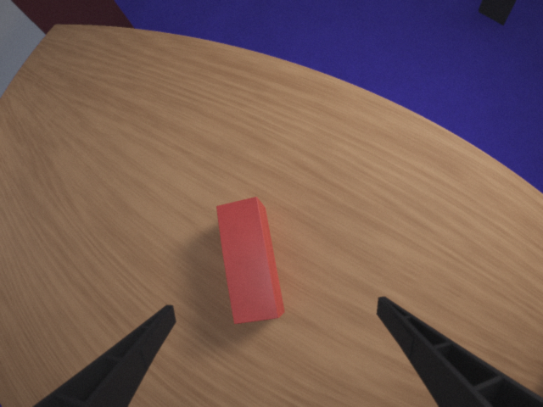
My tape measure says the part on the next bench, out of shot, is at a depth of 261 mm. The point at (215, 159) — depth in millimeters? 296 mm
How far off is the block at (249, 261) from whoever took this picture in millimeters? 220 mm
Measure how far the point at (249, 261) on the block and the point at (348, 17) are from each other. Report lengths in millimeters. 1790 mm
